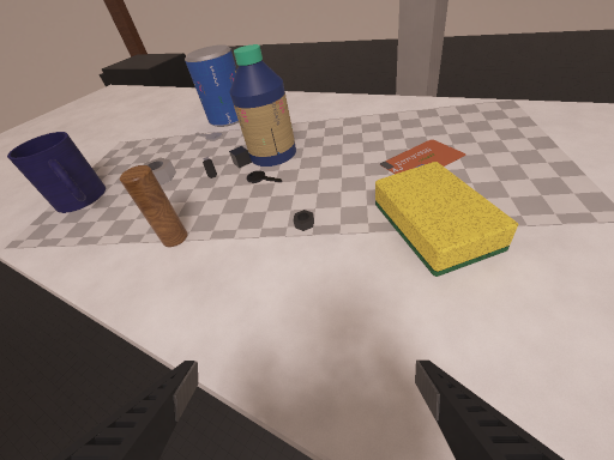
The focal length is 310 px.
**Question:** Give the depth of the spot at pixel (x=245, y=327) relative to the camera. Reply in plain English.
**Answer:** The range from the camera to the spot at pixel (x=245, y=327) is 24.4 centimeters.

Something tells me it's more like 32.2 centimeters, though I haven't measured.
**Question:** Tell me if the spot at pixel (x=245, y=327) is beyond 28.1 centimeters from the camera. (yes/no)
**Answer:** No

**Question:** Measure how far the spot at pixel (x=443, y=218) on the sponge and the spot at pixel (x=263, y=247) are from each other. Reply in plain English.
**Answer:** The spot at pixel (x=443, y=218) on the sponge and the spot at pixel (x=263, y=247) are 16.5 centimeters apart.

